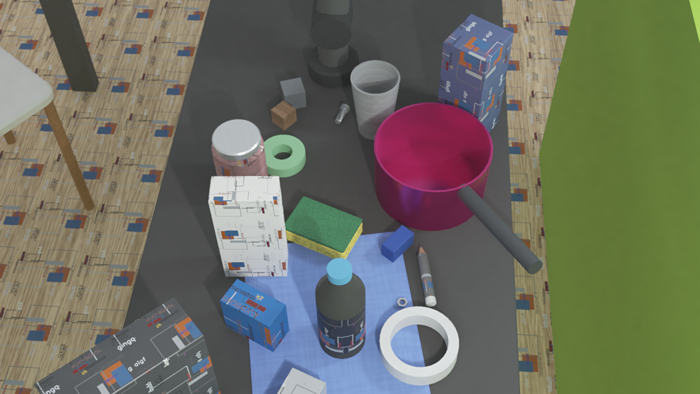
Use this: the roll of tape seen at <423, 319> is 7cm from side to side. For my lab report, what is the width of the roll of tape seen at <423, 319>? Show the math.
Real size ≈ 7.0 cm (given)
So the width is 7.0 cm.
